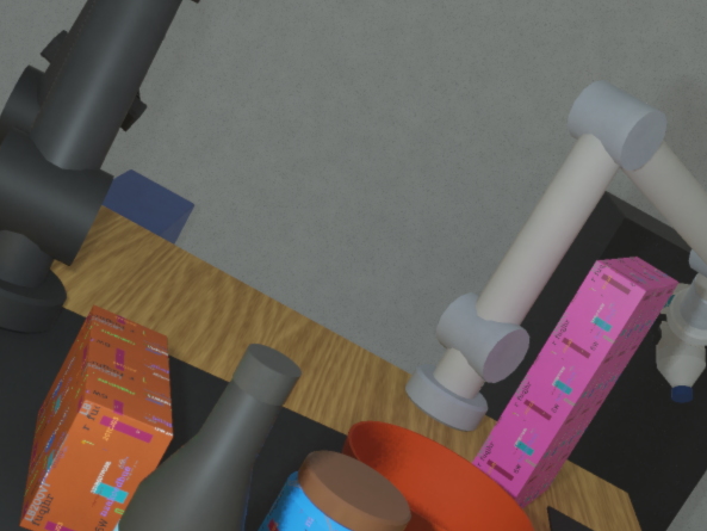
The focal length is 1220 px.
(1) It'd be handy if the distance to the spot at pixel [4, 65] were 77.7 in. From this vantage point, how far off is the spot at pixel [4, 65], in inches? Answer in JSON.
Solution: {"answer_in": 180.8}
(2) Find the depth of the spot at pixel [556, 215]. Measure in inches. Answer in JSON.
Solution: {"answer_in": 54.4}
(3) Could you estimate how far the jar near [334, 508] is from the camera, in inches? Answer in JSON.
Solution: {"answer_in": 29.5}
